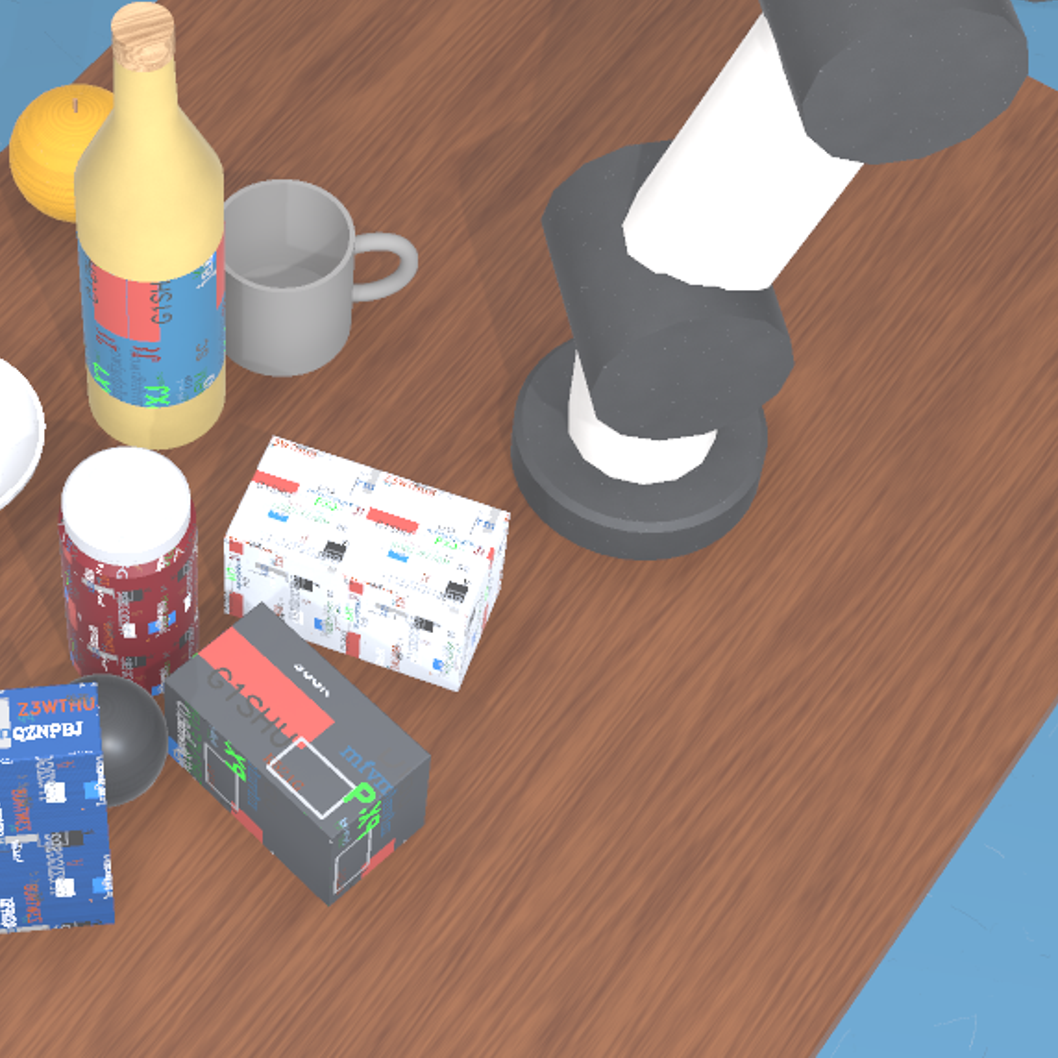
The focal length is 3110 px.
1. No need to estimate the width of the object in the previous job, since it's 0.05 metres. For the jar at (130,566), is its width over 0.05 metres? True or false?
true
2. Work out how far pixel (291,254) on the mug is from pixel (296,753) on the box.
0.36 metres
